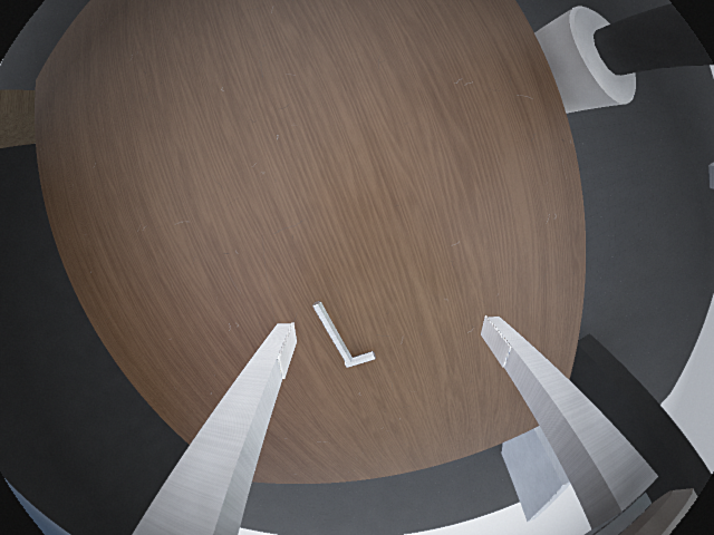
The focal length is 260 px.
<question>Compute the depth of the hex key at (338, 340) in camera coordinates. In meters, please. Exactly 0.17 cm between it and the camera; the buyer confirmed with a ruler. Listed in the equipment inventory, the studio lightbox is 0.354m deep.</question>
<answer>It looks closer to 0.174m, so I'd double-check that 0.17 cm.</answer>
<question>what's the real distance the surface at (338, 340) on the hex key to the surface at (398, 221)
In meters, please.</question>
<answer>0.091m.</answer>
